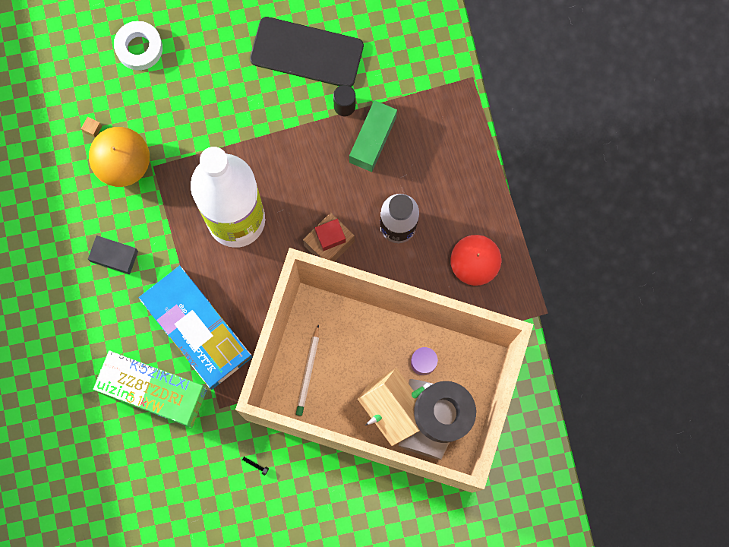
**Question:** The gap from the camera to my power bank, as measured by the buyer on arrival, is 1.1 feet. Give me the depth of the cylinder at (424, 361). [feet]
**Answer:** 5.8 feet

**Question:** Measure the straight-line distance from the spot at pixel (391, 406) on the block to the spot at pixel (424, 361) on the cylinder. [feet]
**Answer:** 0.4 feet

